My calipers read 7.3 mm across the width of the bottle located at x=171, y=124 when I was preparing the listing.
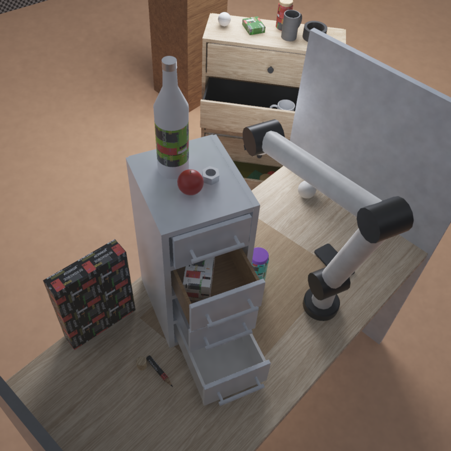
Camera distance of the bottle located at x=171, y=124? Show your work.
7.3 mm can't be right, so I'll go by the picture.
Actual span: about 7.3 cm
Edge pixels: (154, 118), (188, 116)
Span in the image = sqrt((188 - 154)^2 + (118 - 116)^2) = 34 px
Focal length: about 540 px
Depth = focal length * actual span / span in the image = 540 * 7.3 / 34 = 115.9 cm
